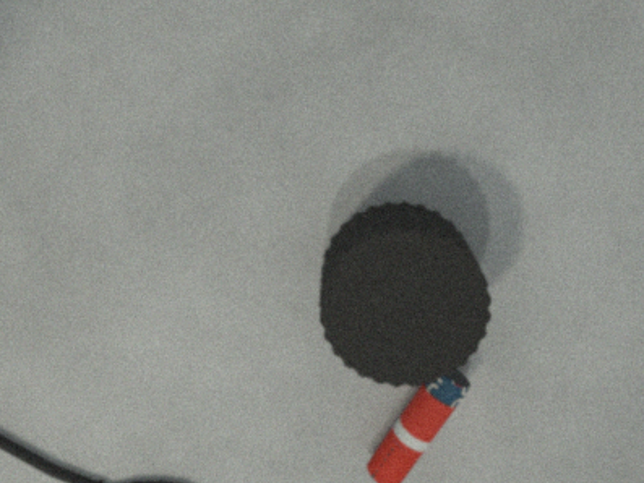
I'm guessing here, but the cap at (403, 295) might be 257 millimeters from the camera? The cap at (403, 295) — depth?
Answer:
220 millimeters
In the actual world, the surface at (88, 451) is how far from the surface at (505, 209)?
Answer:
185 millimeters
